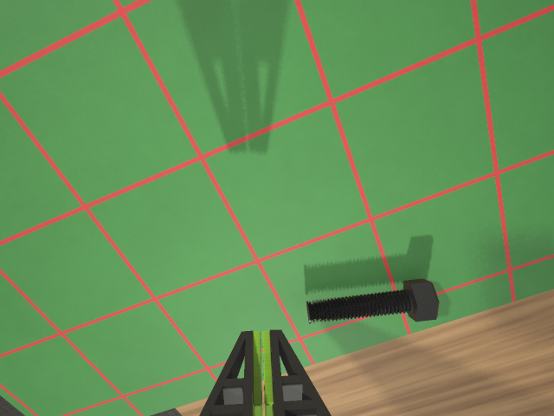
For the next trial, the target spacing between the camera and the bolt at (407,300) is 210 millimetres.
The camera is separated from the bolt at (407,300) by 147 millimetres.
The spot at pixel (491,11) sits 109 millimetres from the camera.
